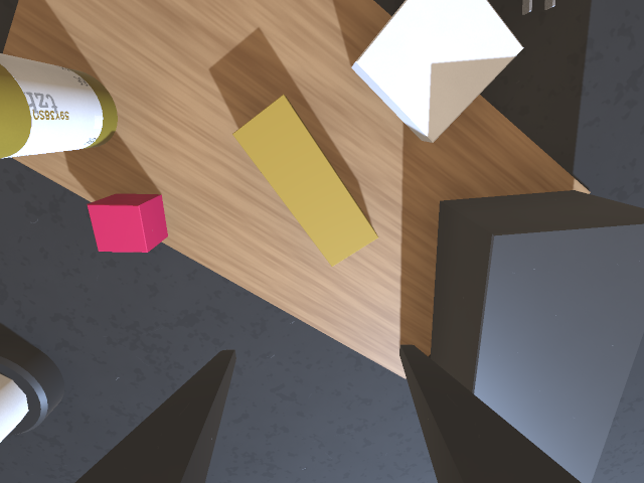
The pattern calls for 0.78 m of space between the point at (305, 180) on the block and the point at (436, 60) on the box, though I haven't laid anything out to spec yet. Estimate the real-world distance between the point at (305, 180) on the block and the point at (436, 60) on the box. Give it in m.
0.1

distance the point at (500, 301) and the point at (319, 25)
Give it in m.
0.19

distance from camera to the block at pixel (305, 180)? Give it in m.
0.19

